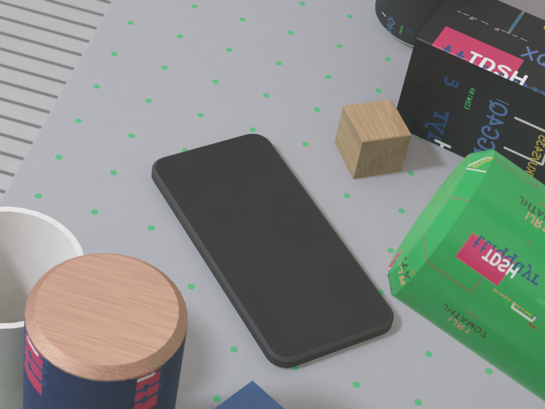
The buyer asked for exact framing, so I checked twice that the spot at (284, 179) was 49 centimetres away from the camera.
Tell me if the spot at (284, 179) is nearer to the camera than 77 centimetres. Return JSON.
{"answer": true}
